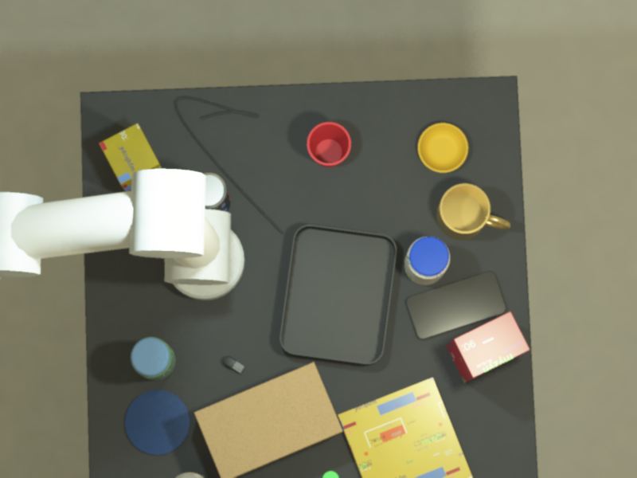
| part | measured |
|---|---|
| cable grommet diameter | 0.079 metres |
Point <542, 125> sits 3.8 metres from the camera.
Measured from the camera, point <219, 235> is 2.66 metres away.
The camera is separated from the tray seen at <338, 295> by 2.86 metres.
